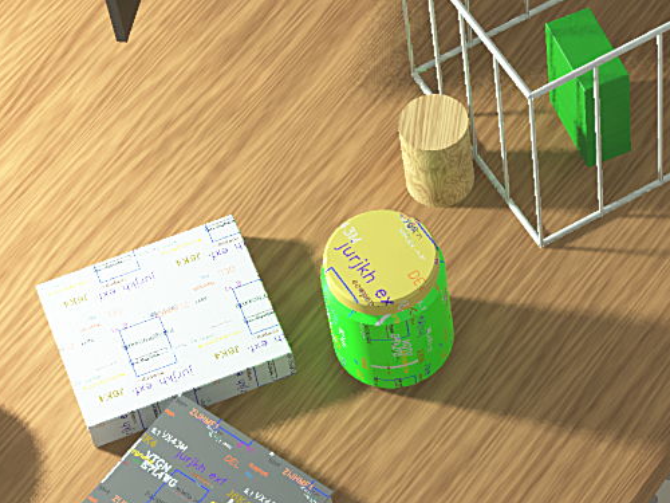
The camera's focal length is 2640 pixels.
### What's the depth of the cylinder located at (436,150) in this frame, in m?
about 1.85 metres

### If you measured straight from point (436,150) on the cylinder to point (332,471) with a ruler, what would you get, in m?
about 0.24 metres

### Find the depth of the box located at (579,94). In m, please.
about 1.86 metres

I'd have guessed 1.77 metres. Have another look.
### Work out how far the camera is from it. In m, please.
about 1.86 metres

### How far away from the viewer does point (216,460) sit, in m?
about 1.77 metres

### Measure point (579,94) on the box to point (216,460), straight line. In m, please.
about 0.36 metres

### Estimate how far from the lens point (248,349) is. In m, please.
about 1.83 metres

